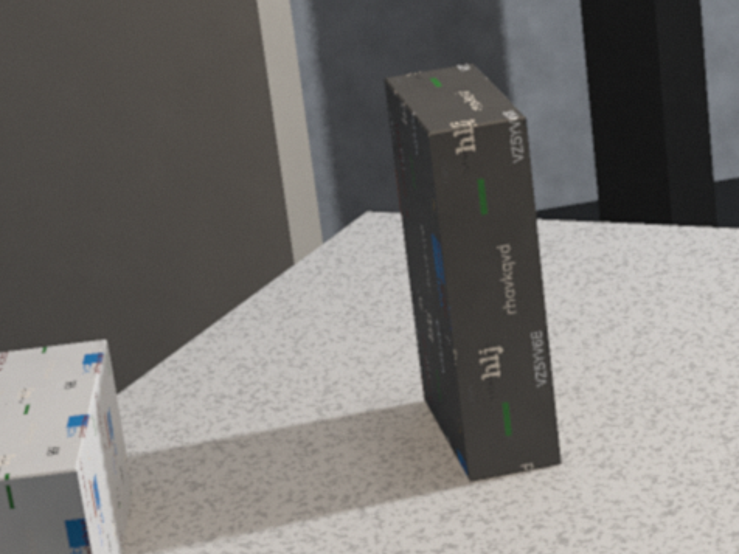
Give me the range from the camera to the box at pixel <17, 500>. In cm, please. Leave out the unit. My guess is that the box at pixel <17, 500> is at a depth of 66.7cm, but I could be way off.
83.7
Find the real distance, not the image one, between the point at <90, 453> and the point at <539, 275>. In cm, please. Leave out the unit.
20.1
